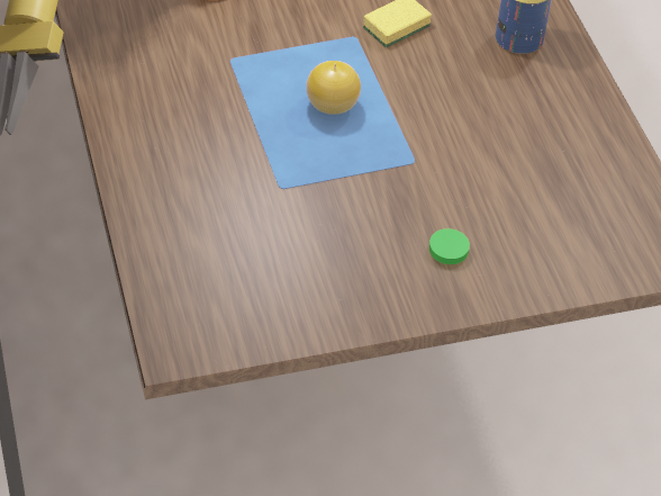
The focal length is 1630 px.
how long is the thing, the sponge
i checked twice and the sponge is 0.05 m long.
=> 0.05 m
